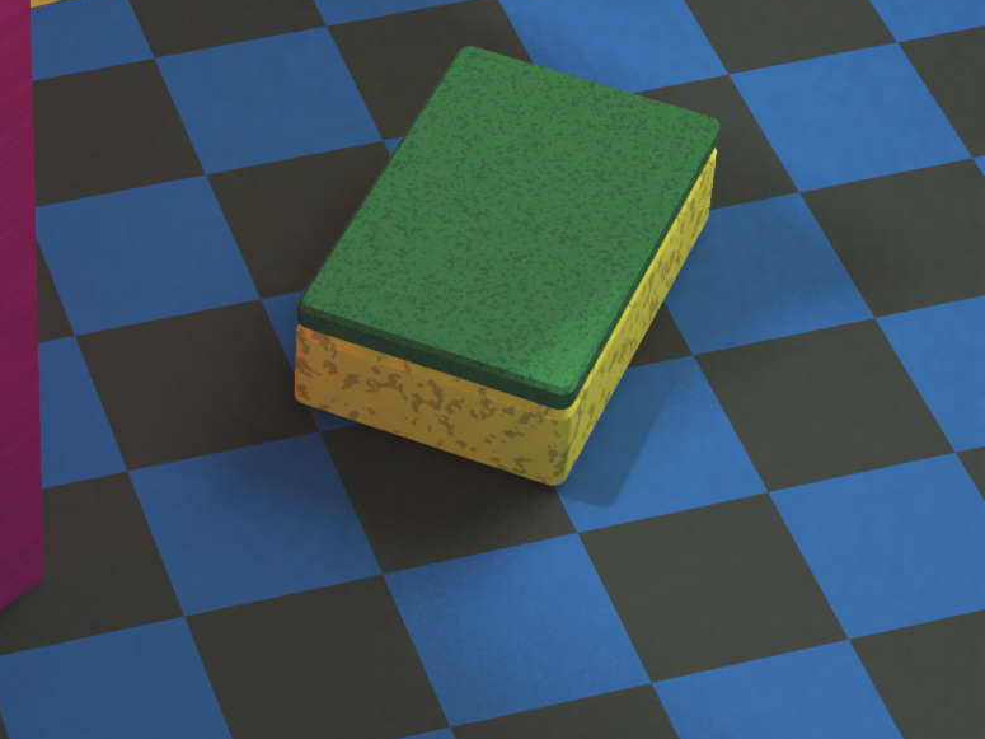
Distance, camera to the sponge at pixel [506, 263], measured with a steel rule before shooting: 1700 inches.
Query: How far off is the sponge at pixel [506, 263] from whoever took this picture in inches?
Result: About 31.1 inches, going by the photo. Is 1700 inches a typo?
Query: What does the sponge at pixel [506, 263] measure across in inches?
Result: 2.4 inches
